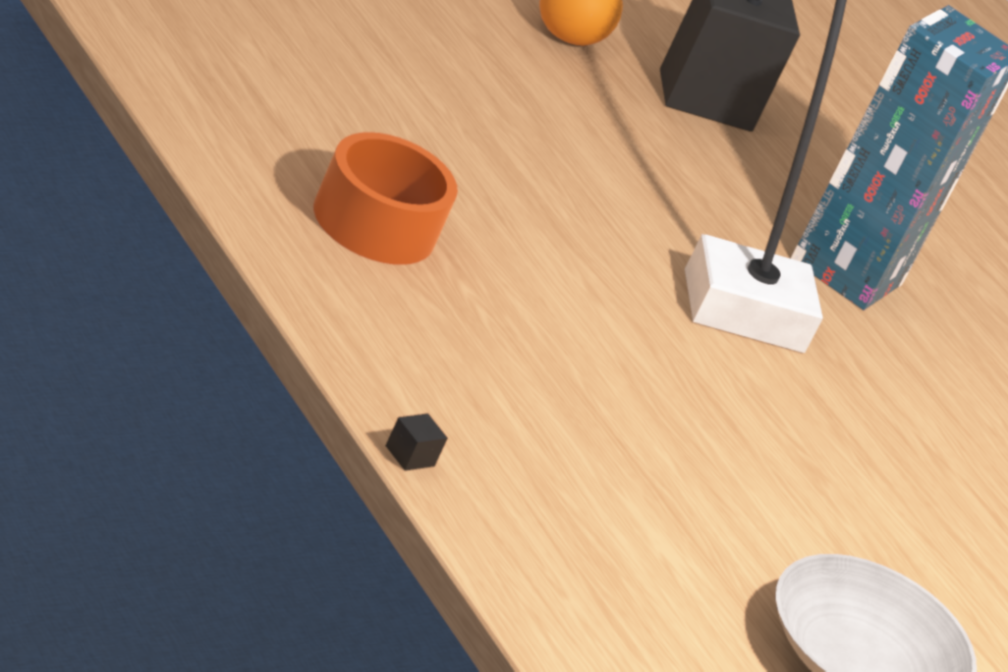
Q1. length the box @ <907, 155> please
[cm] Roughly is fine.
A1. 23 cm.

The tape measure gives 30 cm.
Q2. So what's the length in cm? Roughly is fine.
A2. 30 cm.

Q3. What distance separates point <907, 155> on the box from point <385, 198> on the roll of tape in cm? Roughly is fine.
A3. 53 cm.

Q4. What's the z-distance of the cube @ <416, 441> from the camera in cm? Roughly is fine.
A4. 287 cm.

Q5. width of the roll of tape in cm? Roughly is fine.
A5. 12 cm.

